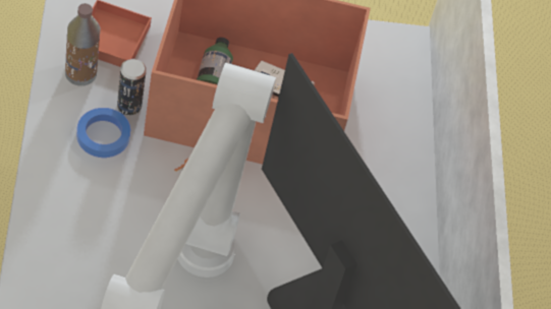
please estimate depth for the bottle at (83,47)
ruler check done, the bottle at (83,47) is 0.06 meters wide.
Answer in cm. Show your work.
True span = 6.0 cm (from the question)
Endpoints: (66, 43), (97, 45)
Span in the image = √((97 - 66)² + (45 - 43)²) = 31 px
Focal length ≈ 1530 px
Distance from the camera = focal length · true span / span in the image = 1530 · 6.0 / 31 = 296.1 cm
